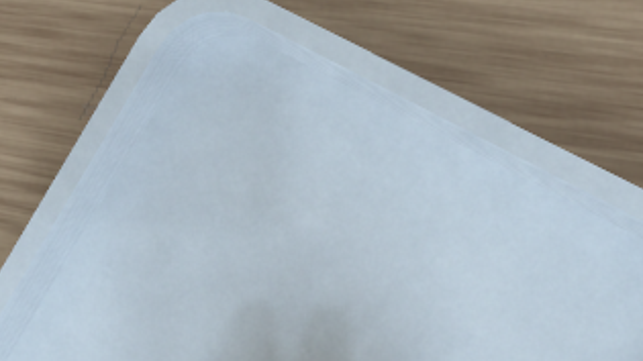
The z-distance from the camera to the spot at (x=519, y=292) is 181 mm.
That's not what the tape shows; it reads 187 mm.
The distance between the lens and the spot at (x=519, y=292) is 187 mm.
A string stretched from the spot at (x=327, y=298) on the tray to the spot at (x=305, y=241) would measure 15 mm.
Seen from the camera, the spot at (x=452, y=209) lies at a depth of 193 mm.
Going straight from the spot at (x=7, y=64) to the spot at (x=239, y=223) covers 82 mm.
